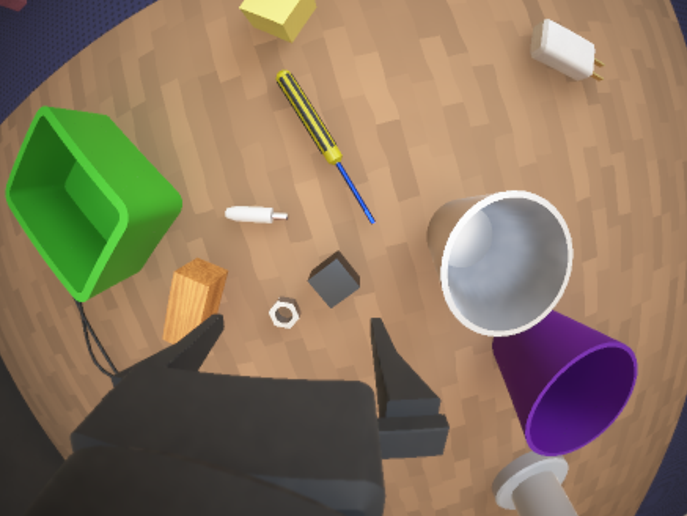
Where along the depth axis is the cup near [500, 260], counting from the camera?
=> 0.2 m
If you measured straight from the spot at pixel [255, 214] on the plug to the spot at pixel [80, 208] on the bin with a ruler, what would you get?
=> 0.17 m
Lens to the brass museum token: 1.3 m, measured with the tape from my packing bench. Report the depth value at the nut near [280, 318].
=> 0.24 m
